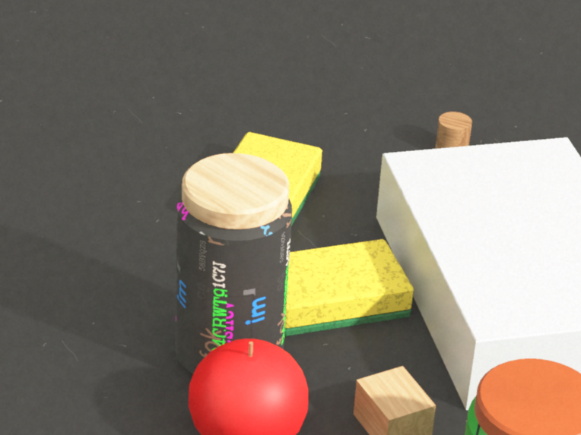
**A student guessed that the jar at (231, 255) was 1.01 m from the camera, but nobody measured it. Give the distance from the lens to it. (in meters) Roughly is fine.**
The jar at (231, 255) is at a depth of 1.07 m.

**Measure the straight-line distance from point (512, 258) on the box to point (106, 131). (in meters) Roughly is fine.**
The direct distance between point (512, 258) on the box and point (106, 131) works out to 0.38 m.

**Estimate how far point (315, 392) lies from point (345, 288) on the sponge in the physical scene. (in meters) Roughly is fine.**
The direct distance between point (345, 288) on the sponge and point (315, 392) works out to 0.09 m.

